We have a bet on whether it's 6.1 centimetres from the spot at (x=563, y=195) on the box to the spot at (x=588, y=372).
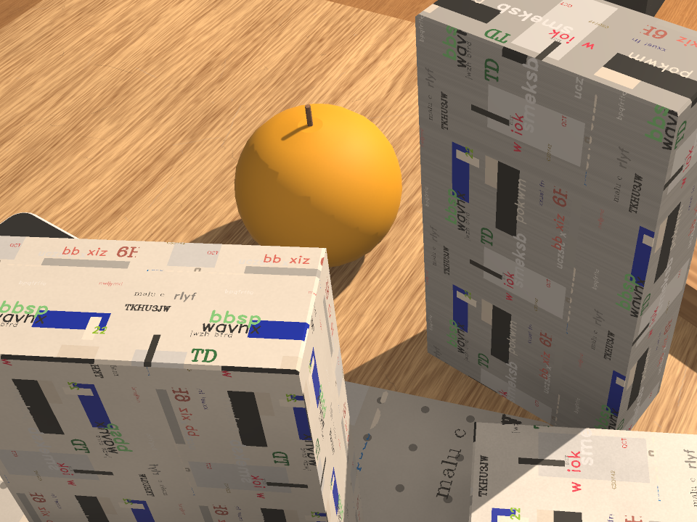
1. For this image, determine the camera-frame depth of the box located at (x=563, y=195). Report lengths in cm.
30.3 centimetres.
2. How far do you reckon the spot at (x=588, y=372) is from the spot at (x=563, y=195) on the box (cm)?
8 centimetres.
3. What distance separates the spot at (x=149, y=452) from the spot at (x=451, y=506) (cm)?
15.7 centimetres.
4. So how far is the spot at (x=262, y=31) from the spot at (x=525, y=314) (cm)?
33.1 centimetres.
